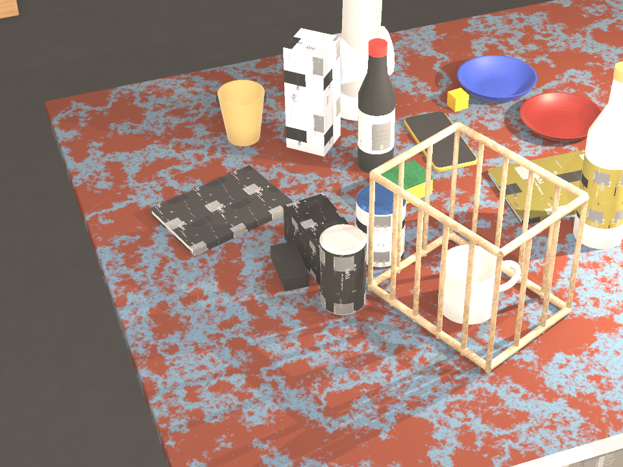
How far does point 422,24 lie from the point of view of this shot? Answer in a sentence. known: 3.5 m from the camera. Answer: No need to estimate: it's 3.5 m.
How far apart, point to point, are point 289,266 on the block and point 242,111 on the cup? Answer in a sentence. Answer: I get 0.3 m.
